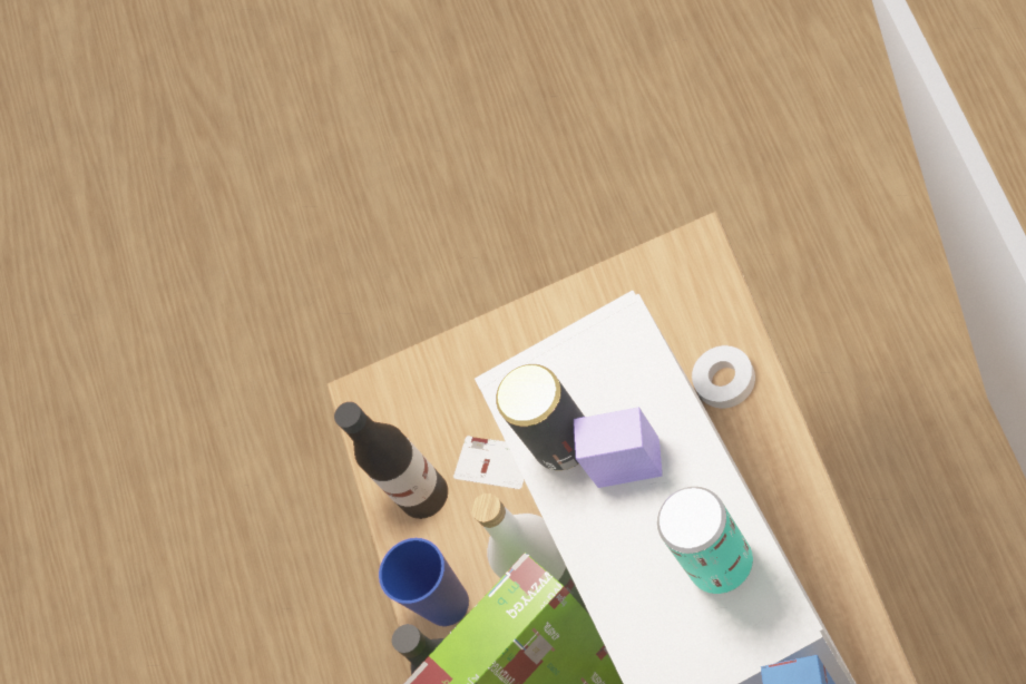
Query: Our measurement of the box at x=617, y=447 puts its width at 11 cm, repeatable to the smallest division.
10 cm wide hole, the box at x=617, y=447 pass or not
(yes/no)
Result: No.
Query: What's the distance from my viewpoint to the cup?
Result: 300 cm.
